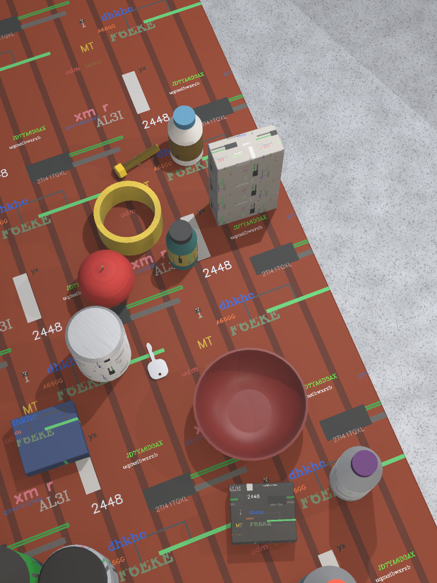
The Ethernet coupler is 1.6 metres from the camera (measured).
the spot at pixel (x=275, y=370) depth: 1.3 metres
